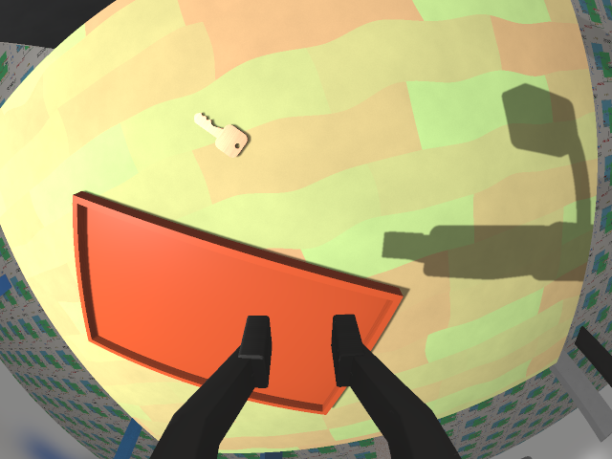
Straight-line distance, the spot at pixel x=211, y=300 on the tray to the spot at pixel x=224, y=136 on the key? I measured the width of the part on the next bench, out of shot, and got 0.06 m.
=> Close to 0.15 m.
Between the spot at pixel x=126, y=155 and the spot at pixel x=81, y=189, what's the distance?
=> roughly 0.07 m
